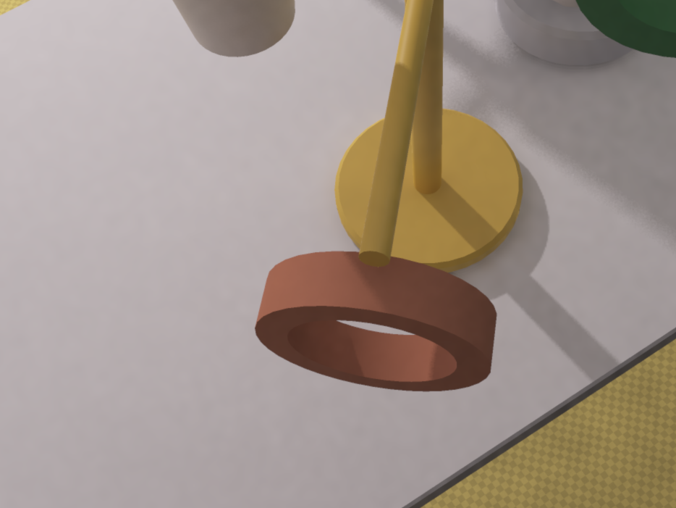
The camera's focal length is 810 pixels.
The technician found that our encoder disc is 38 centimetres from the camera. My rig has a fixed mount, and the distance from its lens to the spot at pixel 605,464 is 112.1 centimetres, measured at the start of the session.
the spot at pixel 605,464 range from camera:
112.1 centimetres
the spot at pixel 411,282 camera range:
31.6 centimetres
